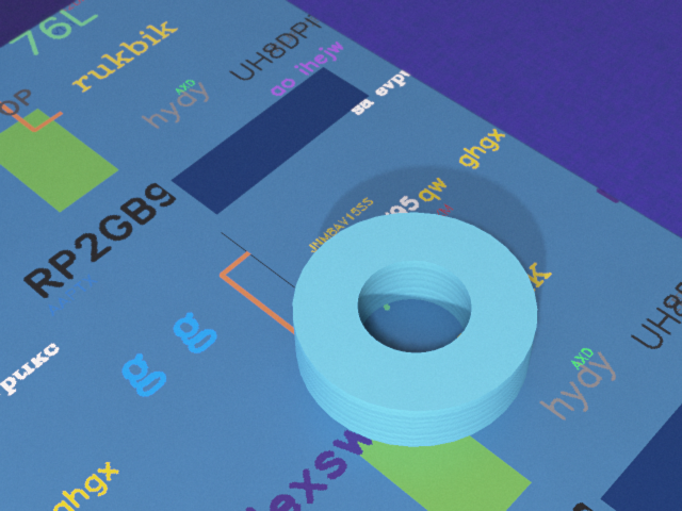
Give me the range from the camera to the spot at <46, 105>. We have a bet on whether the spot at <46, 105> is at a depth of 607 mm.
Approximately 403 mm.
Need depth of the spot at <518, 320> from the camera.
The spot at <518, 320> sits about 319 mm away.
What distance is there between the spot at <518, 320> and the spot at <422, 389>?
Somewhere around 35 mm.
